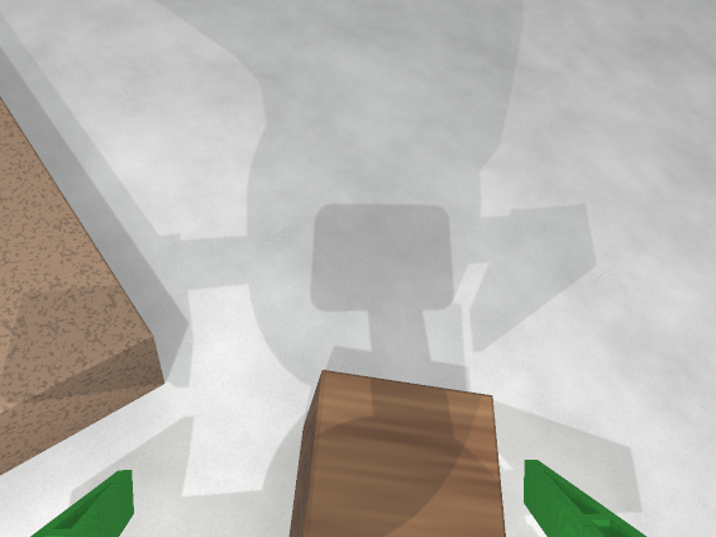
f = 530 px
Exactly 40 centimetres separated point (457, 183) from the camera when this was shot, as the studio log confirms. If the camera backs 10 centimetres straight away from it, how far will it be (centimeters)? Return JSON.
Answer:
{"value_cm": 50}
